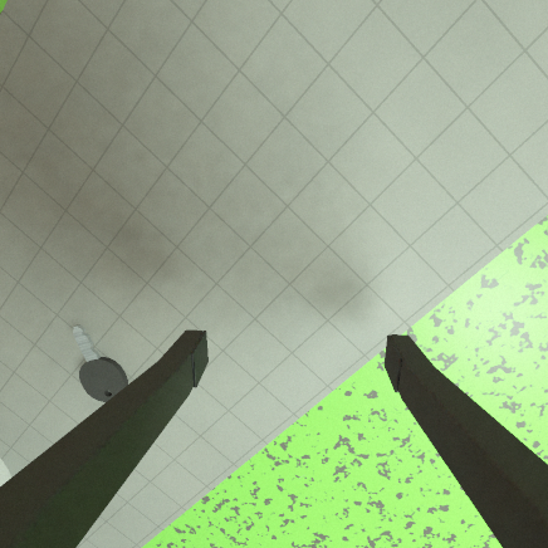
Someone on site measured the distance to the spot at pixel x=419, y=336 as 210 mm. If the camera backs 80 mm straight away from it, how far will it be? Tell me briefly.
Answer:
It works out to 290 mm.
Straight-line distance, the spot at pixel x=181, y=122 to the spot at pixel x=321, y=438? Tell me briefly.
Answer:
It comes to 211 mm.
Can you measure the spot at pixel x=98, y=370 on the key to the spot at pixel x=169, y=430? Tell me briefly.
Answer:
It comes to 64 mm.
